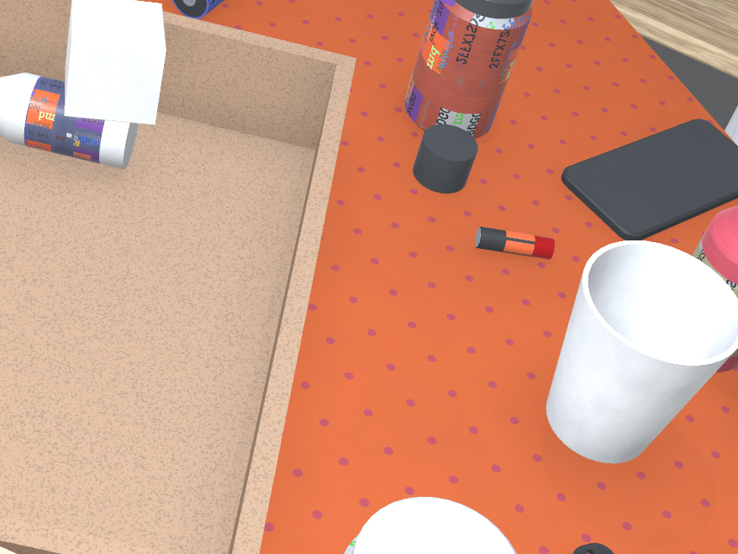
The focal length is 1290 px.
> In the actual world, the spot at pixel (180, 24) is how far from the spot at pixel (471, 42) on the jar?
189 mm
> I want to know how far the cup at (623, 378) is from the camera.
676 mm
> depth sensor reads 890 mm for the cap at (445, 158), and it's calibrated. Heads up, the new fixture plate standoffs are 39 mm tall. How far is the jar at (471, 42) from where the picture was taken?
887 mm
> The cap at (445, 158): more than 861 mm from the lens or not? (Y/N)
Y
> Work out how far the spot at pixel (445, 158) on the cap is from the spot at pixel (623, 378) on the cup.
245 mm
